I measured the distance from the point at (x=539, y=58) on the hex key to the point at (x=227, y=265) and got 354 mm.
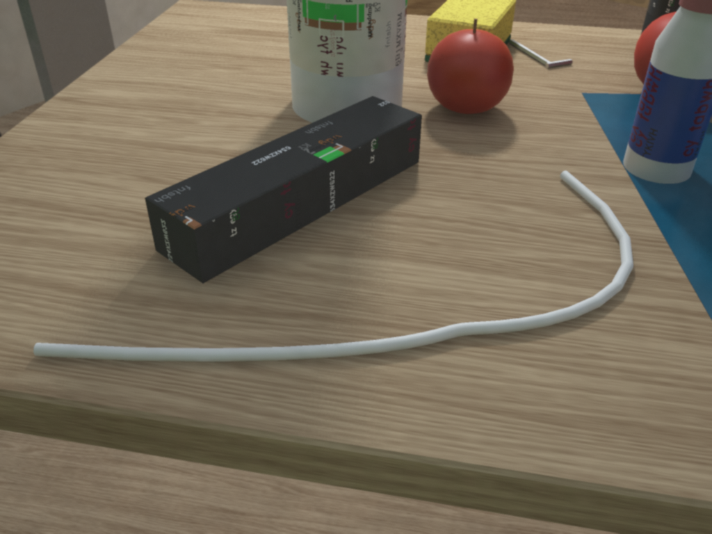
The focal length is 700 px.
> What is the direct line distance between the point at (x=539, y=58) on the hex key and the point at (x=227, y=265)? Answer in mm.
You said it's 354mm.
